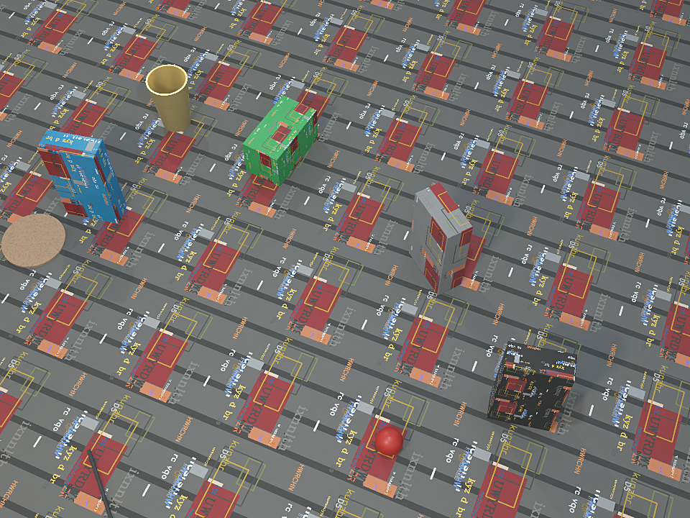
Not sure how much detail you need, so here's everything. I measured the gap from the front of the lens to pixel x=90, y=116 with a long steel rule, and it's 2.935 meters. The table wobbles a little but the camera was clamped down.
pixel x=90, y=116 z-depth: 2.935 meters.
